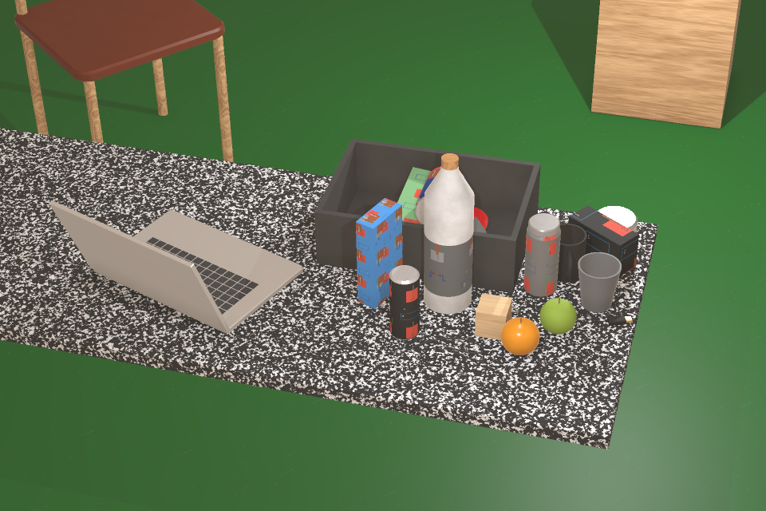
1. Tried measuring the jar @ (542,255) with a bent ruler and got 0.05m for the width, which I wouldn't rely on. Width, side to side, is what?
0.06m.
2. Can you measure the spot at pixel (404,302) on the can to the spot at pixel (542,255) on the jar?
0.28m.
